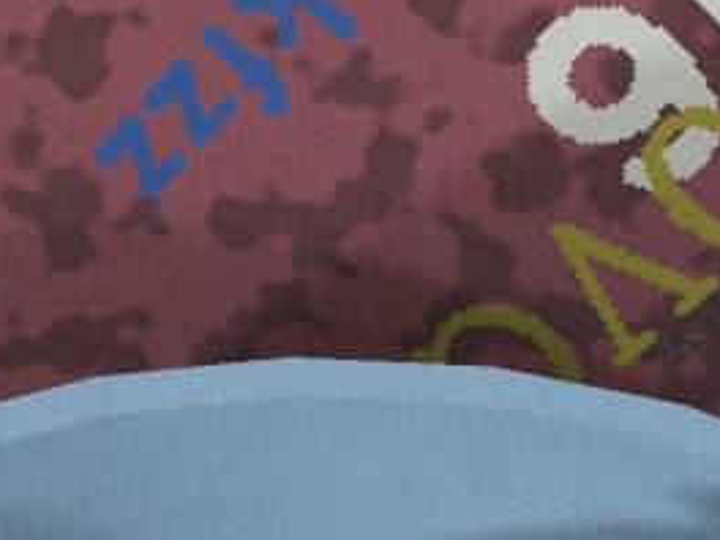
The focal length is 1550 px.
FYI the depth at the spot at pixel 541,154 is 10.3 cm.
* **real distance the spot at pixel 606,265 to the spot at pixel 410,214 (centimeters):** 1.4
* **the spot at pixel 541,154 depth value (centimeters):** 10.3
